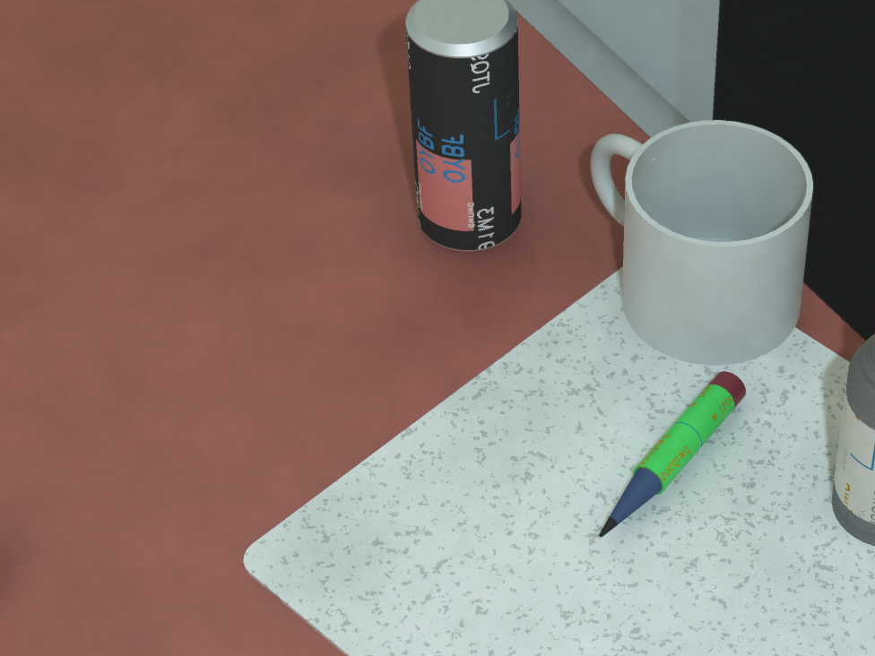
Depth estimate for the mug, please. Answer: ~114.4 cm
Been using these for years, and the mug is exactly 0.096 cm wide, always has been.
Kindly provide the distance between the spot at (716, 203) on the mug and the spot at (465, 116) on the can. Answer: ~13.9 cm
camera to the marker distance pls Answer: ~104.8 cm
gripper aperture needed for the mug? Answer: About 8.9 cm, going by the photo. Is 0.096 cm a typo?
